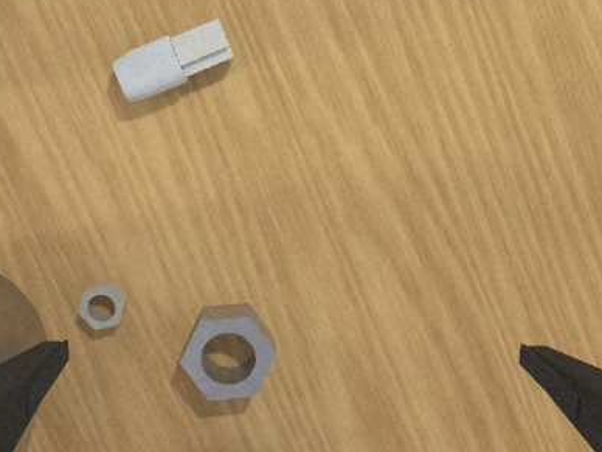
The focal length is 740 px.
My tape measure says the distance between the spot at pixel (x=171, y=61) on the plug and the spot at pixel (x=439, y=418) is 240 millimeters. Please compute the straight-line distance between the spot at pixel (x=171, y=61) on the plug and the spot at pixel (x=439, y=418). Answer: I get 240 millimeters.
